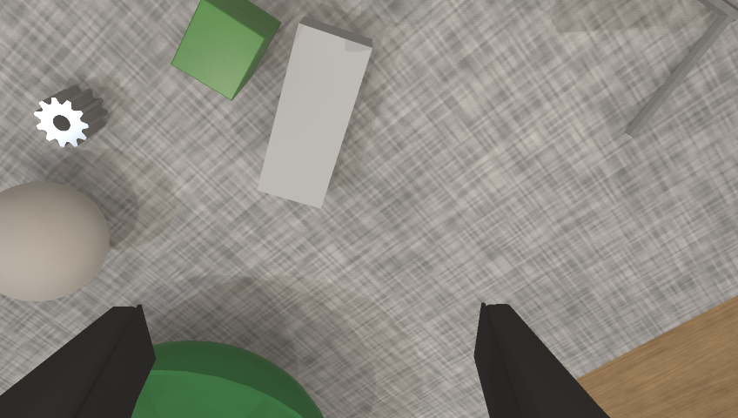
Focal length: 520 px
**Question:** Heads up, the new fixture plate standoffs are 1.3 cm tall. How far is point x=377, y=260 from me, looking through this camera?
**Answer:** 28.5 cm

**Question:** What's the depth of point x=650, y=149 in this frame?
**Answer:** 25.3 cm

